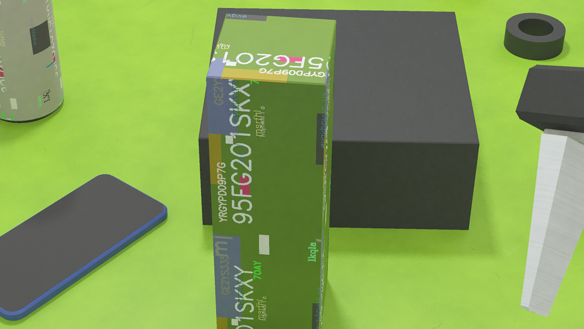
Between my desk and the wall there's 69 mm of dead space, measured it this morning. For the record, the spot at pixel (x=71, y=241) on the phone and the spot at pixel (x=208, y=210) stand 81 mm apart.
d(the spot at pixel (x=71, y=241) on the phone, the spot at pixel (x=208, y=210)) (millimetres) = 81
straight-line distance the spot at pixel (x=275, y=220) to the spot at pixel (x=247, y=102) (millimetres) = 68
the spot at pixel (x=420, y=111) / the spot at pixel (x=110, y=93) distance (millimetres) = 239
